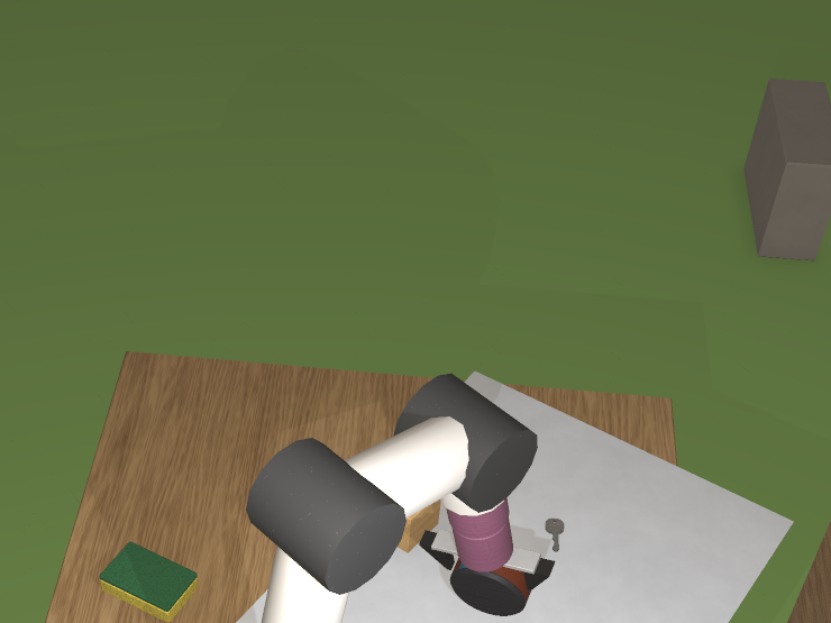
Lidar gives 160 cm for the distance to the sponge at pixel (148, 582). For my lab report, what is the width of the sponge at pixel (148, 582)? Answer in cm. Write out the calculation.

Depth ≈ 160.0 cm (your figure)
Opposite edges: (136, 607), (160, 556)
Size in the image = √((160 − 136)² + (607 − 556)²) = 56 px
Focal length ≈ 1420 px
Real size = depth × size in the image / focal length = 160.0 × 56 / 1420 = 6.3 cm
